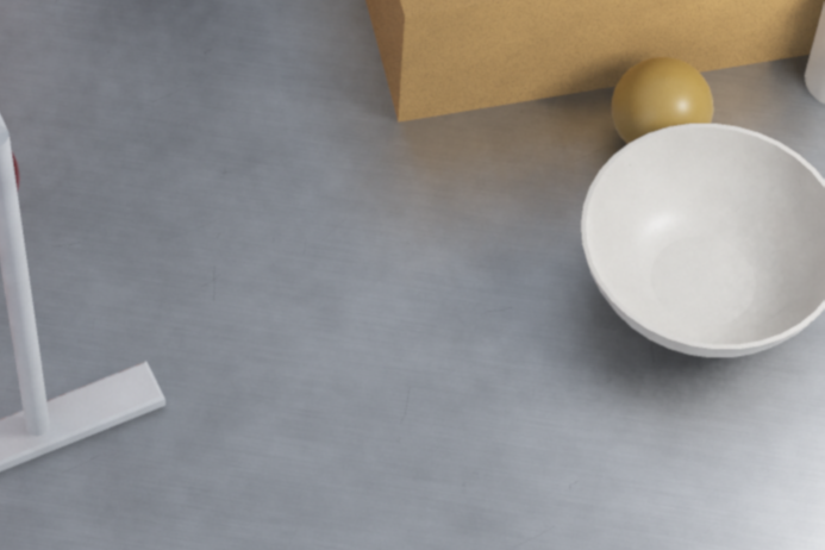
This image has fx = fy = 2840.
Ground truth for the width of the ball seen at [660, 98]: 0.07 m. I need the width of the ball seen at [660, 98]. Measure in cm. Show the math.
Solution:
Physical size = 7.0 cm, as given
No estimate is needed, so the answer is 7.0 cm.
